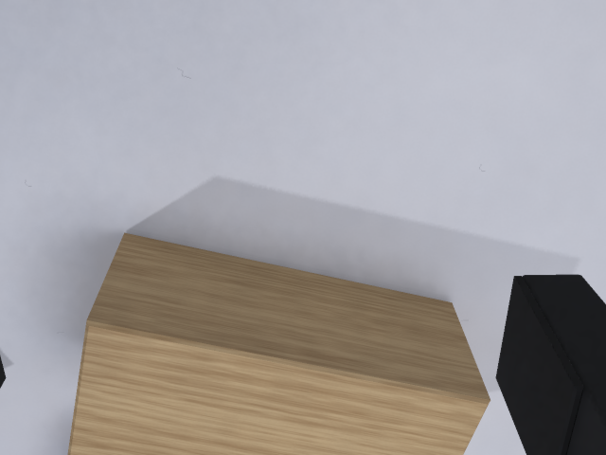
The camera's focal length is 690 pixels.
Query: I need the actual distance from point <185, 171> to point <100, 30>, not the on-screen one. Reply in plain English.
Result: The Euclidean distance from point <185, 171> to point <100, 30> measures 5.3cm.
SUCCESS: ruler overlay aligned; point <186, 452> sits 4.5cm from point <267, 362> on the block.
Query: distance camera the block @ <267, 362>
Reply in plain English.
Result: Along the camera's viewing axis, the block @ <267, 362> is 20.3cm out.
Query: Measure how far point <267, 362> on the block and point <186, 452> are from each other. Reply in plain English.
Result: The vector from point <267, 362> on the block to point <186, 452> has a length of 4.5cm.
